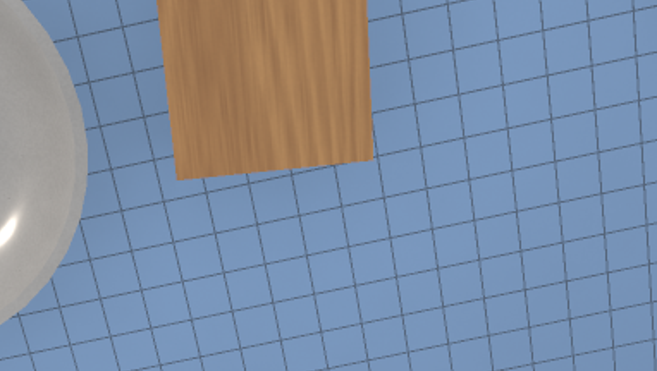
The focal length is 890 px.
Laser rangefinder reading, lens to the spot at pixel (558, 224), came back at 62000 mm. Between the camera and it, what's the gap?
I think there's been a mix-up: it looks like 253 mm, not 62000 mm.
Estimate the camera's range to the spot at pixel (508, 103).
Around 242 mm
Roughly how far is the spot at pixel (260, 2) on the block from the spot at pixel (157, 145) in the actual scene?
Around 53 mm
